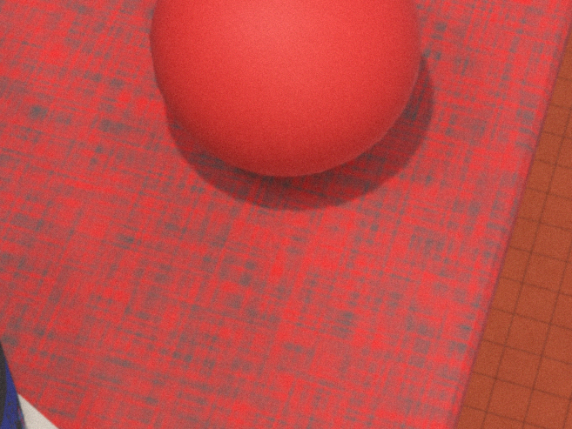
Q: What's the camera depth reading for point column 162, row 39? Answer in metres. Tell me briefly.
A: Maybe 0.41 metres.
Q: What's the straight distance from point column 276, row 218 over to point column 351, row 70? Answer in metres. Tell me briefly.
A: Looks like 0.056 metres.
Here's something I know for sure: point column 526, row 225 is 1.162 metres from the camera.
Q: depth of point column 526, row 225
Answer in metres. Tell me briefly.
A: The depth is 1.162 metres.
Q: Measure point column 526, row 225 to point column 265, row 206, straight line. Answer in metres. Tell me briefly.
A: I get 0.744 metres.
